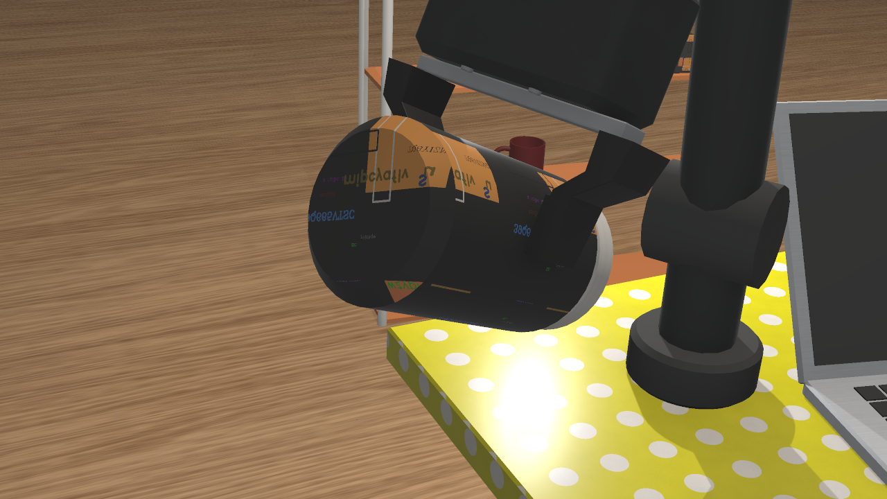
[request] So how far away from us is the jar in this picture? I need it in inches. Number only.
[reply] 13.6
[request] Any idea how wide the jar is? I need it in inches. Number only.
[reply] 2.6
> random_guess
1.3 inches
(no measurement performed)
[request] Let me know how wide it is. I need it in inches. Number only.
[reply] 2.6
